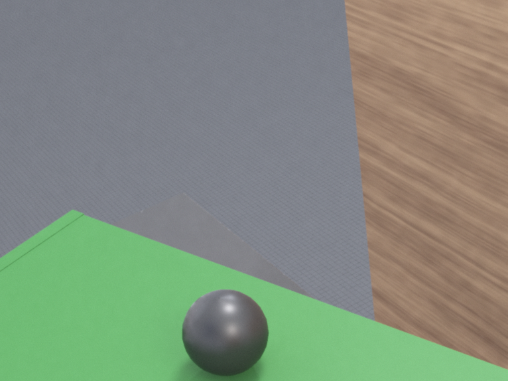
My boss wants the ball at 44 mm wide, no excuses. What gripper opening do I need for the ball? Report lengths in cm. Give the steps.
Distance ≈ 44.2 cm
Edge pixels: (194, 302), (255, 363)
Size in pixels = √((255 - 194)² + (363 - 302)²) = 86 px
Focal length ≈ 980 px
Actual size = distance · size in pixels / focal length = 44.2 · 86 / 980 = 3.9 cm
